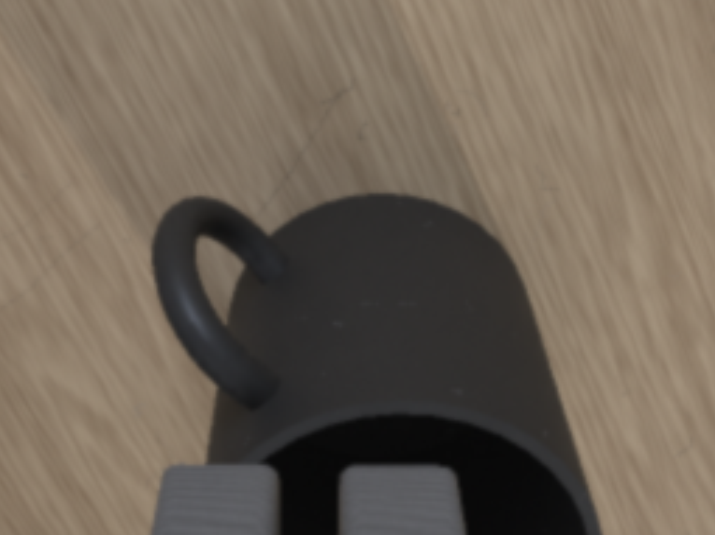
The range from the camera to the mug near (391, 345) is 10.3 inches.
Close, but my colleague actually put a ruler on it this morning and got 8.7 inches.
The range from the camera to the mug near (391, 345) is 8.7 inches.
